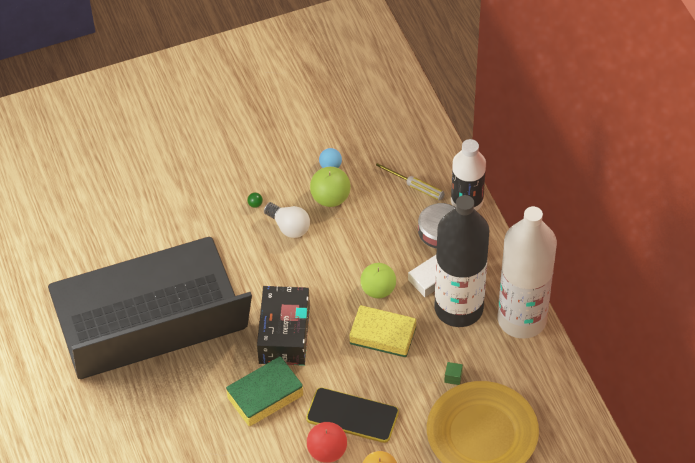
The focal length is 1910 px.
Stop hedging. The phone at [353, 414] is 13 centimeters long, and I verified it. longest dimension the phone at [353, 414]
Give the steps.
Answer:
True size ≈ 13.0 cm (as stated)
Answer: 13.0 cm
